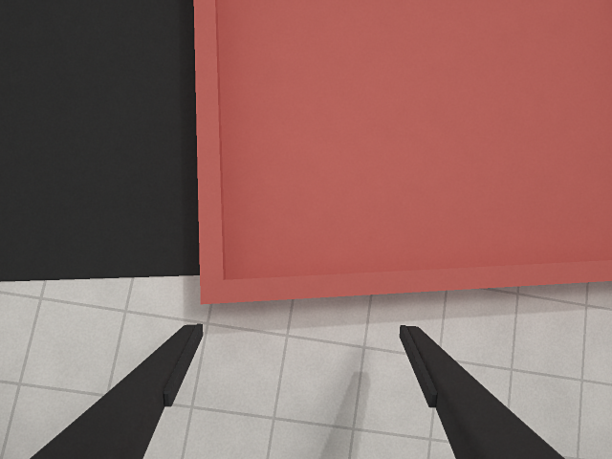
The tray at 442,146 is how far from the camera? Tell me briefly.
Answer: Its depth is about 186 mm.
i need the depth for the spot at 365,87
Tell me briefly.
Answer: About 186 mm from the camera.
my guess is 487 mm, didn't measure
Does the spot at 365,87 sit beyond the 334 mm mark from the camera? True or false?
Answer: false
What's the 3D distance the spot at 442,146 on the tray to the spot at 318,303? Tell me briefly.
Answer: Roughly 80 mm in a straight line.
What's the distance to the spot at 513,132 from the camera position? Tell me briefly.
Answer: That's 190 mm.
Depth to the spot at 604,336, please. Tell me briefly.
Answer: Approximately 185 mm.
